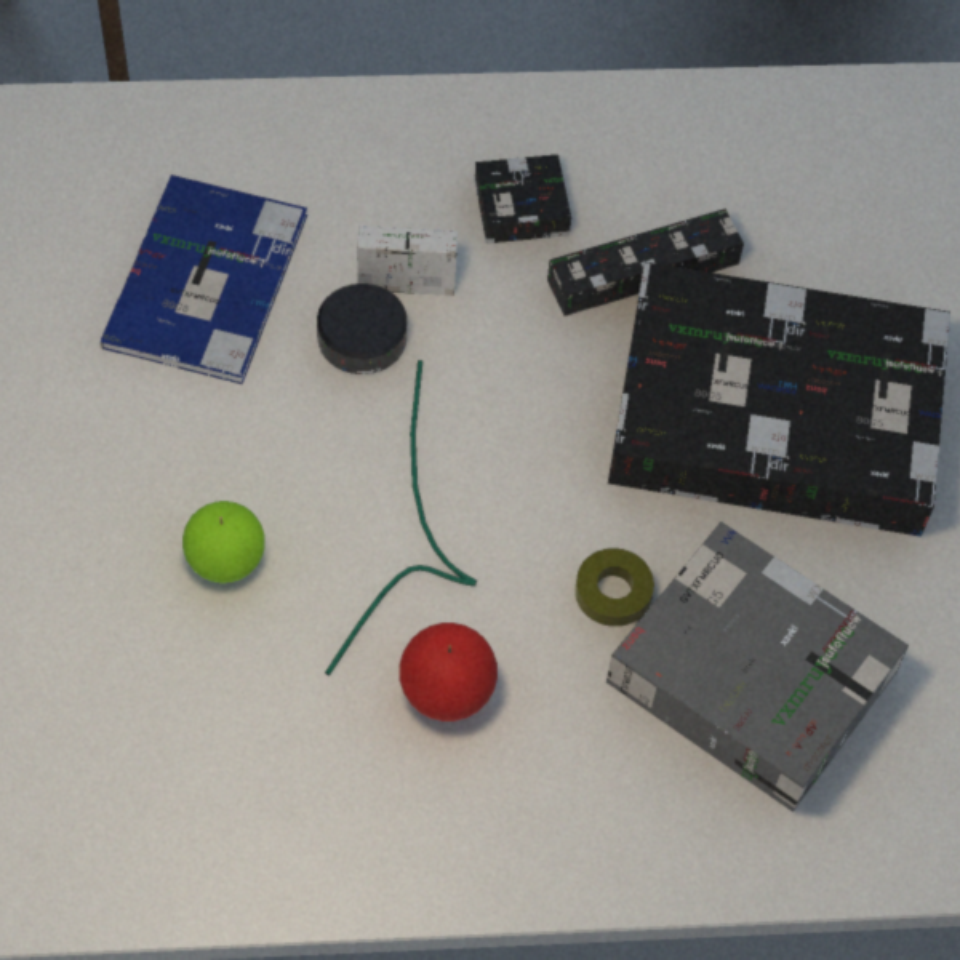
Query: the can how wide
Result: About 0.08m.
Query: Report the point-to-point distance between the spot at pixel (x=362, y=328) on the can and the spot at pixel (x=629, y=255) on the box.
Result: About 0.27m.
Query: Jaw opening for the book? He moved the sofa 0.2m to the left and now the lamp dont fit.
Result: About 0.14m.
